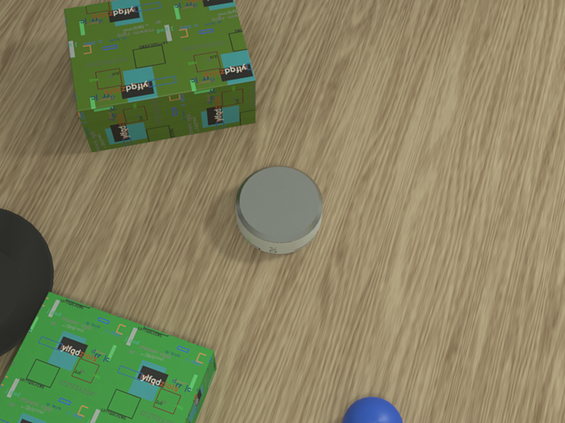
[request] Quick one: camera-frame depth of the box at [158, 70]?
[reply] Around 75.1 cm.
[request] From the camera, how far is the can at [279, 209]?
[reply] 72.9 cm.
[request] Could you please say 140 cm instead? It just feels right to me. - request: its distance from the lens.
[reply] It's roughly 72.9 cm from the lens.
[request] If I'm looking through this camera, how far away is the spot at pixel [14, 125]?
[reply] The spot at pixel [14, 125] sits about 80.6 cm away.
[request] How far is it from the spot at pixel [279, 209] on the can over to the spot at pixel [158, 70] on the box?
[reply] roughly 18.5 cm
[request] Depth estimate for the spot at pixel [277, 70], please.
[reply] Depth: 84.9 cm.
